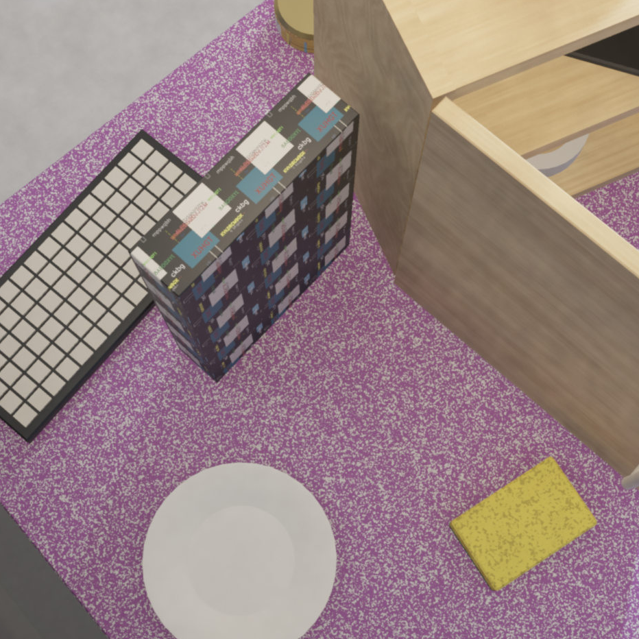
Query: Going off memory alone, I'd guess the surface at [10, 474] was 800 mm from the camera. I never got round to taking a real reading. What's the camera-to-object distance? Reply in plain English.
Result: The range from the camera to the surface at [10, 474] is 1011 mm.
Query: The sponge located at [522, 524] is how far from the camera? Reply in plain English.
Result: The camera sees the sponge located at [522, 524] at a depth of 974 mm.
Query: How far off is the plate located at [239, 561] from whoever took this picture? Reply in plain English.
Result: The depth of the plate located at [239, 561] is 986 mm.
